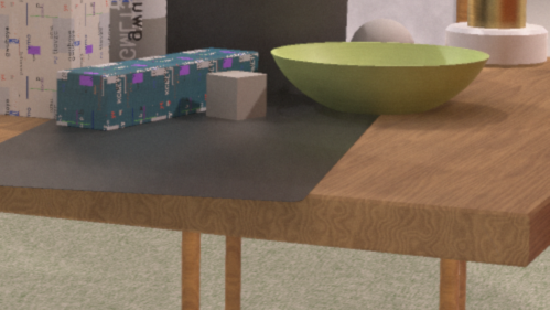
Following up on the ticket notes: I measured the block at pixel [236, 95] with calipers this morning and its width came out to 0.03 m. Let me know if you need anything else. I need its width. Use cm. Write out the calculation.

Actual span = 3.0 cm (your figure)
So the width is 3.0 cm.
